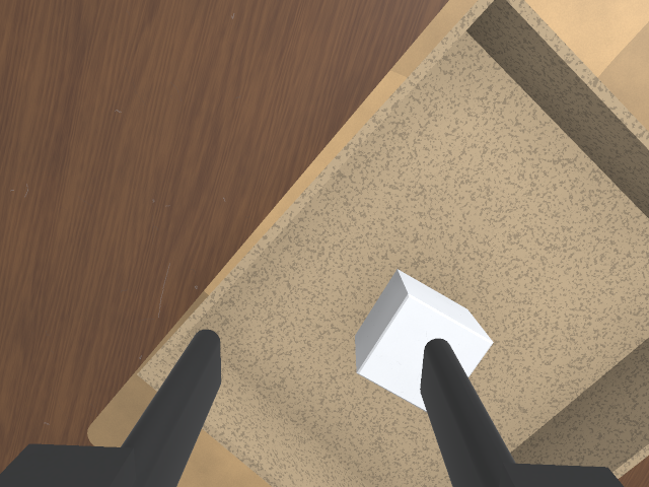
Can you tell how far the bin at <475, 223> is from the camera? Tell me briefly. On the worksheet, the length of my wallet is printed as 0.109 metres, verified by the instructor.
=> The depth of the bin at <475, 223> is 0.269 metres.
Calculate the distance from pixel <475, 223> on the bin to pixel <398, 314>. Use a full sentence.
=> A straight line from pixel <475, 223> on the bin to pixel <398, 314> would be 0.083 metres long.
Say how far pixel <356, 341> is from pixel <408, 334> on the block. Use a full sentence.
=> Going straight from pixel <408, 334> on the block to pixel <356, 341> covers 0.052 metres.
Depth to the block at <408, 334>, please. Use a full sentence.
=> The block at <408, 334> has a depth from the camera of 0.23 metres.
